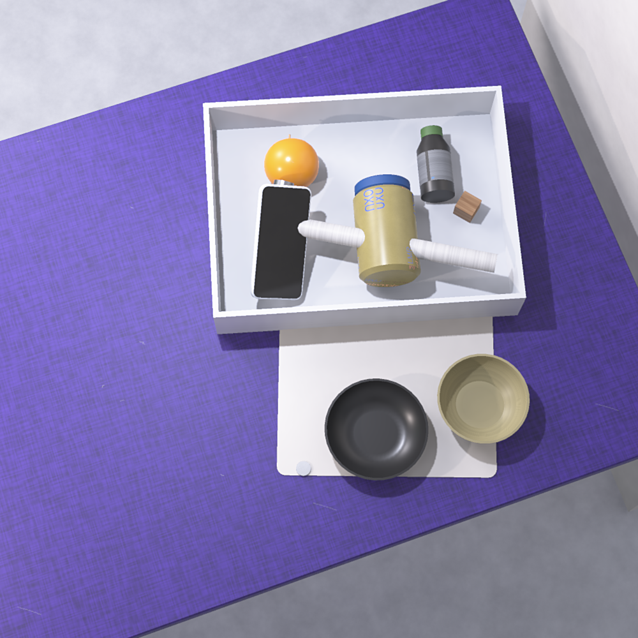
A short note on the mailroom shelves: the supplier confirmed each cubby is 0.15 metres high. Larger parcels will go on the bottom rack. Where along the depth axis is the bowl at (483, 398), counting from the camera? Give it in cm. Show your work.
Physical size ≈ 11.7 cm
Opposite edges: (437, 398), (529, 398)
Size in pixels = 529 − 437 = 92 px
Focal length ≈ 1370 px
Depth = focal length × physical size ÷ size in pixels = 1370 × 11.7 ÷ 92 = 174.2 cm
